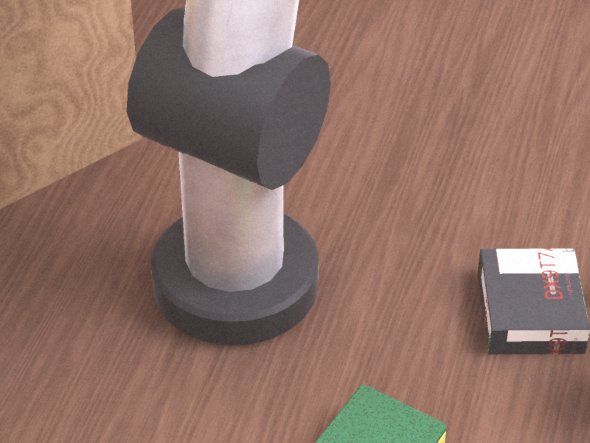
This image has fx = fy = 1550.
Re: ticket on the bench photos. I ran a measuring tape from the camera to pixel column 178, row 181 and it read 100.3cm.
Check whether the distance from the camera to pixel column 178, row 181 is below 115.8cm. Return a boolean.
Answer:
true
